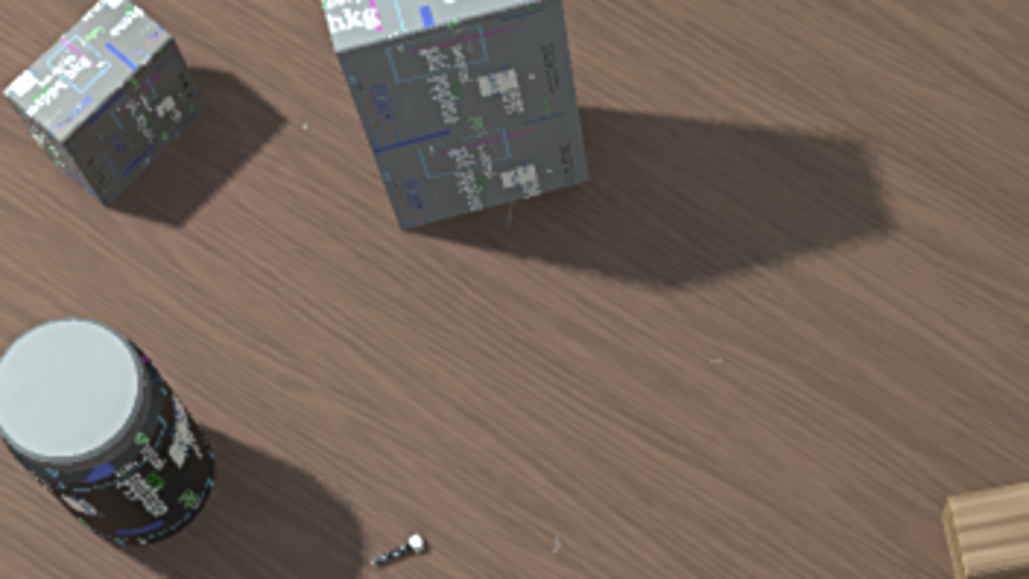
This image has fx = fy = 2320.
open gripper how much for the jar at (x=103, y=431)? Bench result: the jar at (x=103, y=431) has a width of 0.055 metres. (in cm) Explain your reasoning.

Actual span = 5.5 cm (from the question)
Answer: 5.5 cm
